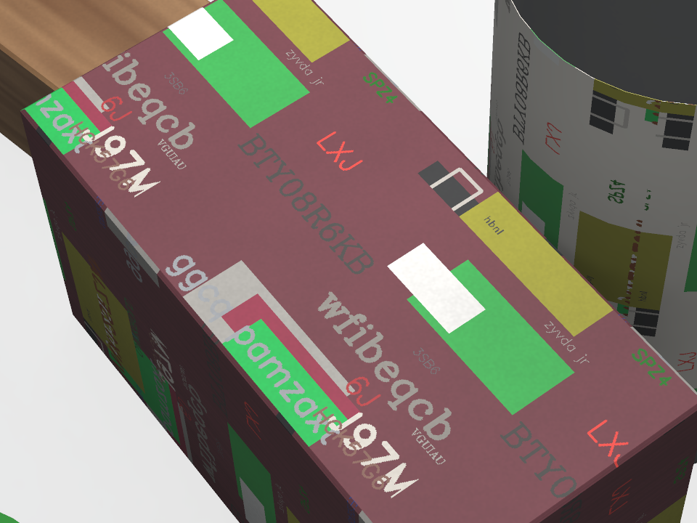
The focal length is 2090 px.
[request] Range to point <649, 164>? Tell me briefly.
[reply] Somewhere near 14.2 inches.
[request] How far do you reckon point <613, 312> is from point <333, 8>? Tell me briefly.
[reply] Looks like 6.7 inches.
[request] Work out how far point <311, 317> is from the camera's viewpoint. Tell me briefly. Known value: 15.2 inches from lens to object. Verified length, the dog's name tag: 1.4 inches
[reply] From what you told me, 15.2 inches.
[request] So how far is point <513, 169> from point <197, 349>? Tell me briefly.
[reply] I get 2.7 inches.
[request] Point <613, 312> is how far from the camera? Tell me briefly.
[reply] 15.1 inches.
